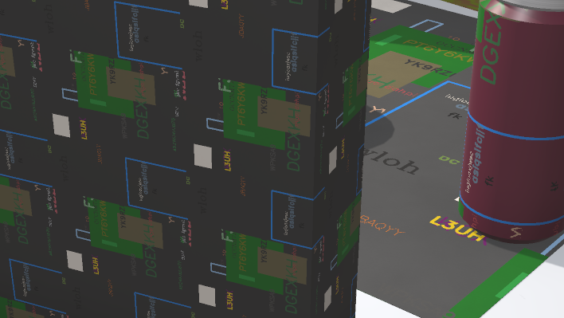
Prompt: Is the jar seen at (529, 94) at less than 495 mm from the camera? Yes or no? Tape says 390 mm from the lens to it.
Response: yes

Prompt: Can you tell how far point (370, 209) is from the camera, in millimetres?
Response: That's 449 mm.

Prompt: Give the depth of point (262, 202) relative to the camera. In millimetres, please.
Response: The camera is 303 mm from point (262, 202).

